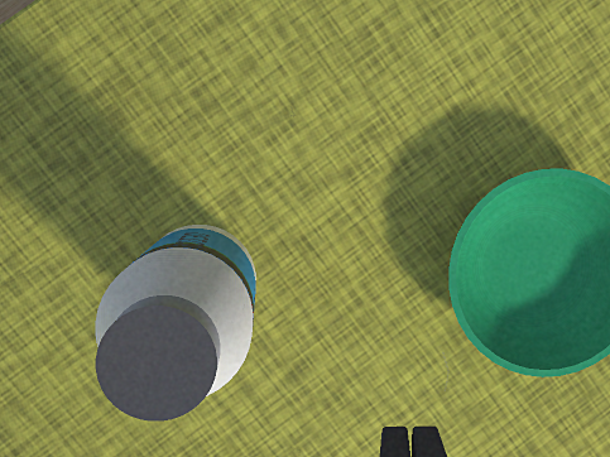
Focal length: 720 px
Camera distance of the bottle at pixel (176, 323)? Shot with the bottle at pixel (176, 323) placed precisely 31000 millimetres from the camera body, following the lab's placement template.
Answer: I think there's been a mix-up: it looks like 185 millimetres, not 31000 millimetres.
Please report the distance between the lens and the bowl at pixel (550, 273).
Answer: 306 millimetres
